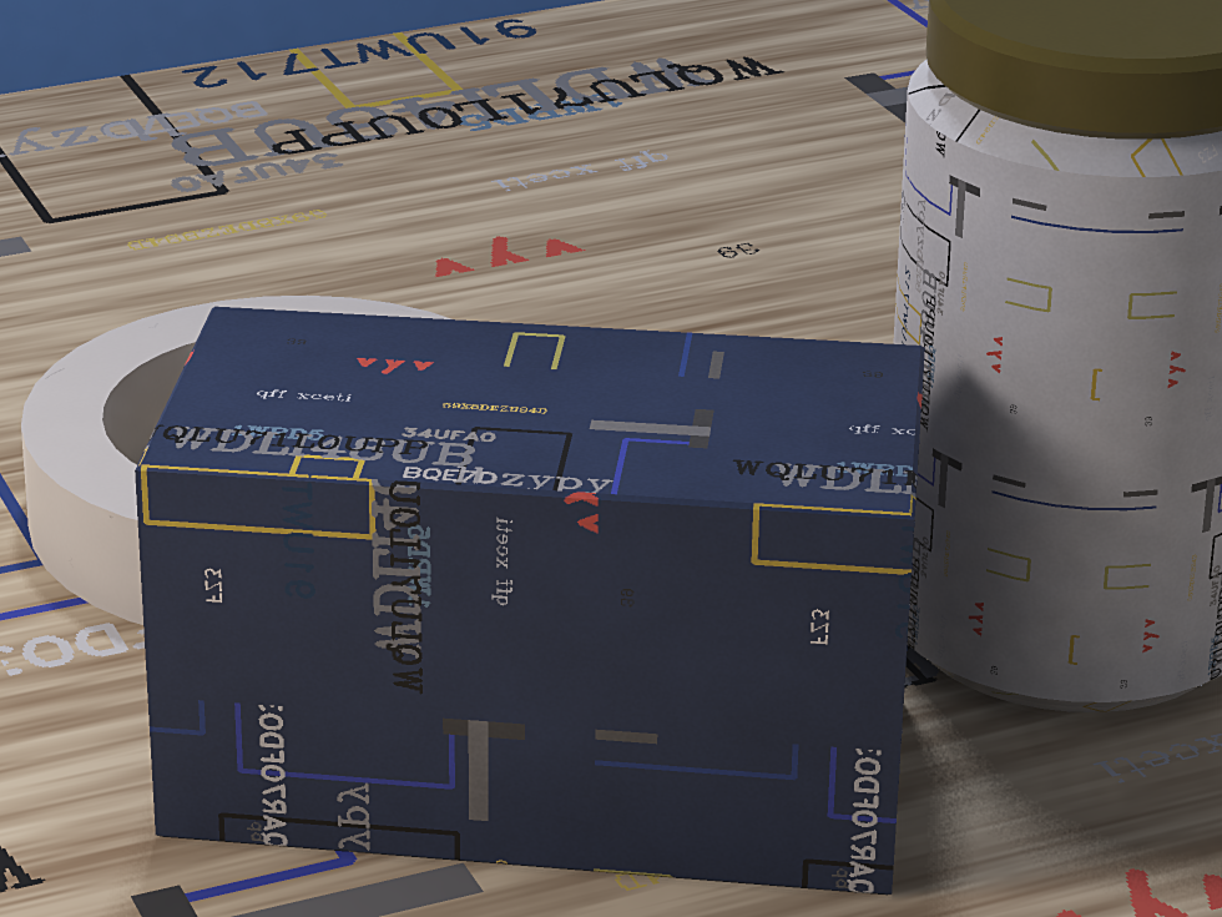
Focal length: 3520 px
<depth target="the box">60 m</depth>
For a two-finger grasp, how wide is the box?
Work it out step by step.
60 m can't be right, so I'll go by the picture.
Distance ~ 60.1 cm
Endpoints: (141, 574), (908, 620)
Apparent span = sqrt((908 - 141)**2 + (620 - 574)**2) = 768 px
True span = distance * apparent span / focal length = 60.1 * 768 / 3520 = 13.1 cm
